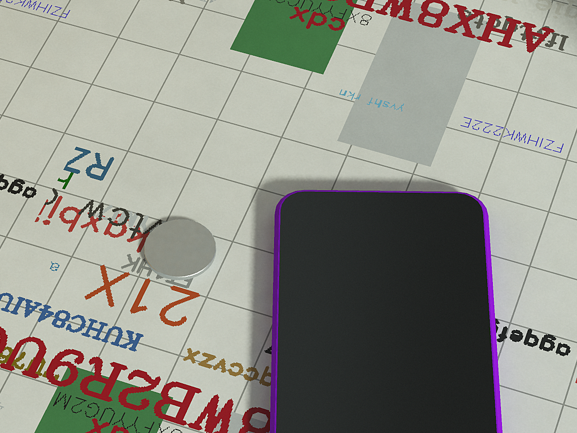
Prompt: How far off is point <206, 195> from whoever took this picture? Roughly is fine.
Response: 65 centimetres.

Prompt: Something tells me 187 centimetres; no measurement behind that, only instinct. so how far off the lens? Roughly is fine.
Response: 65 centimetres.

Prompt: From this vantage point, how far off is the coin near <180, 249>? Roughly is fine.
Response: 63 centimetres.

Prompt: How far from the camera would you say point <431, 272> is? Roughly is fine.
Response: 62 centimetres.

